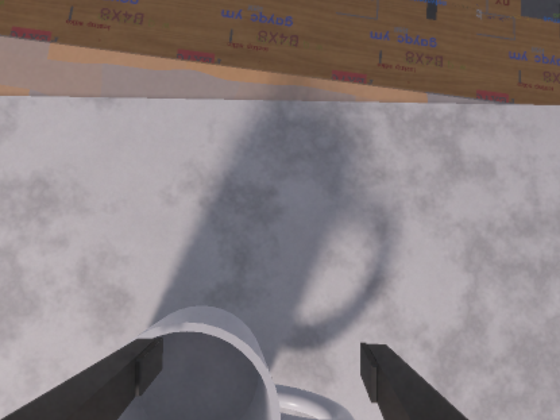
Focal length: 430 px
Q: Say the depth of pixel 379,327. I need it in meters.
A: ~0.24 m.
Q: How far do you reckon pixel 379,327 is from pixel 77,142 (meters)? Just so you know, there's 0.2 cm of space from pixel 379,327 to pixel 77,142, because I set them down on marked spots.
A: Roughly 0.2 m. The 0.2 cm figure must have the wrong number or unit.
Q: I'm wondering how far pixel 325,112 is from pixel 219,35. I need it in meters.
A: ~0.92 m.
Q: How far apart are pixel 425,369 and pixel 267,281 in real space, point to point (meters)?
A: ~0.1 m.
